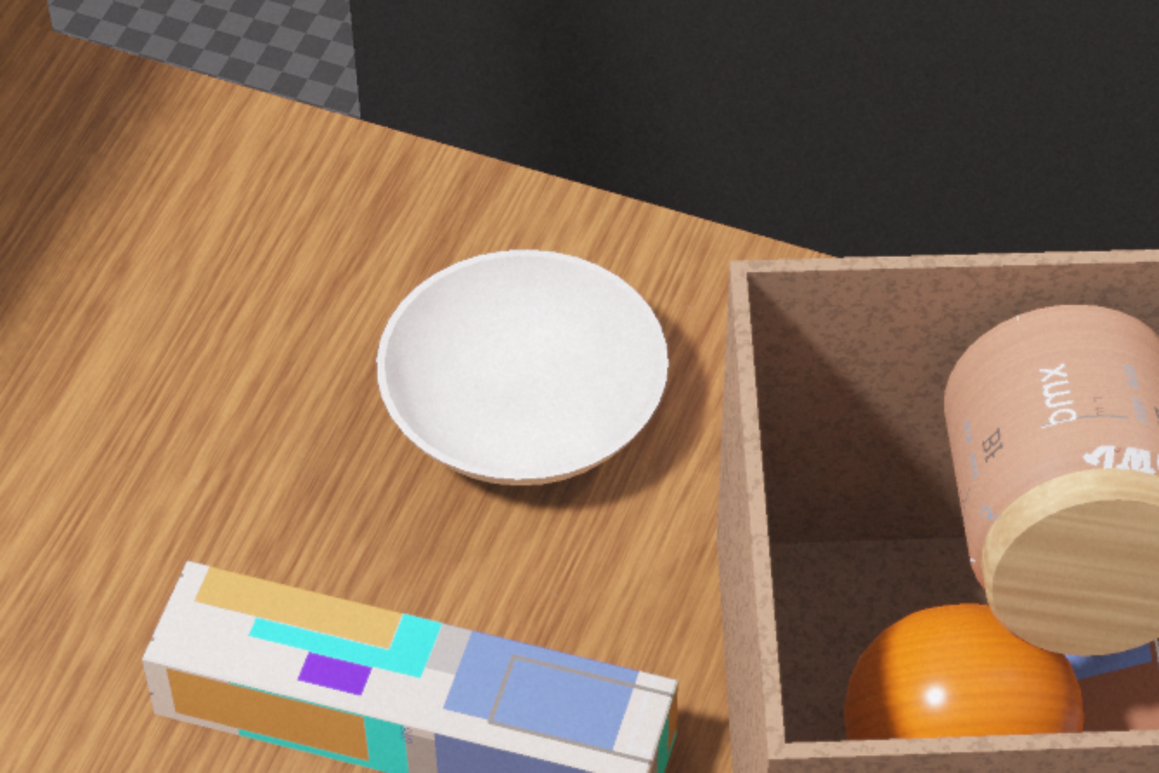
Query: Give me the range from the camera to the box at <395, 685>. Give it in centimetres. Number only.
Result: 109
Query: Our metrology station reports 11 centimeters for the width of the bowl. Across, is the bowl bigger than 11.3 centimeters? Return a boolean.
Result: false
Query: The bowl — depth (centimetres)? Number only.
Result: 118.4
